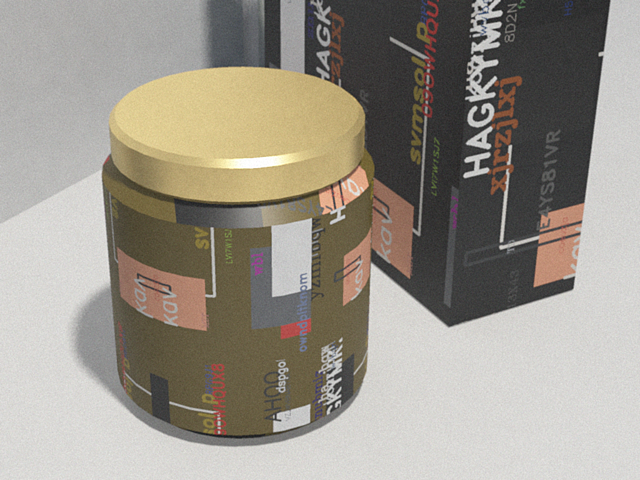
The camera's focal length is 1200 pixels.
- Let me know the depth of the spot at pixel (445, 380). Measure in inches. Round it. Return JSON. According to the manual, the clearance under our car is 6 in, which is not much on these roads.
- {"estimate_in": 17}
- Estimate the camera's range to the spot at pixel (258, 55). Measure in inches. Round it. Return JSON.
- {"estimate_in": 27}
